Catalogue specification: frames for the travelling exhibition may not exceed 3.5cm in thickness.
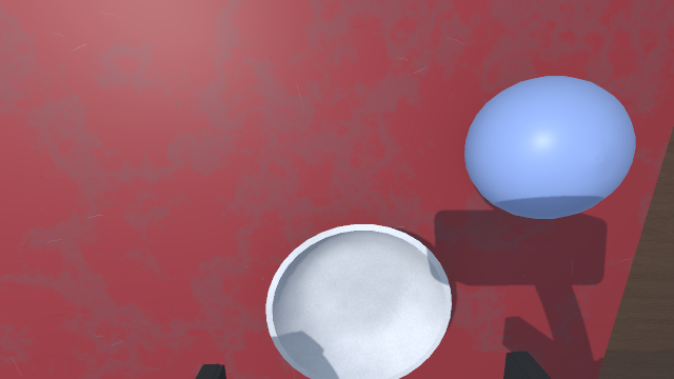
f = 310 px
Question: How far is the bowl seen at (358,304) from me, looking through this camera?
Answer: The camera is 16.8cm from the bowl seen at (358,304).

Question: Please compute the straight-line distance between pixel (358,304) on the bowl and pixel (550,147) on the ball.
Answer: approx 11.6cm

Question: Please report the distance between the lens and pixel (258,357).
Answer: Pixel (258,357) sits about 17.8cm away.

